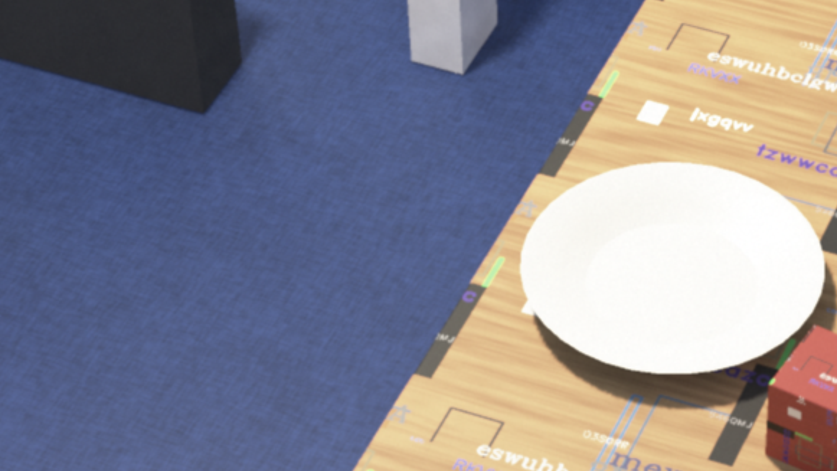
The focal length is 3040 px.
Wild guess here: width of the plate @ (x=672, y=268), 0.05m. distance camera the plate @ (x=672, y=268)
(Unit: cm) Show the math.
Real size ~ 23.0 cm
Endpoints: (522, 267), (823, 267)
Size in pixels = 823 - 522 = 301 px
Distance from the camera = focal length * real size / size in pixels = 3040 * 23.0 / 301 = 232.3 cm
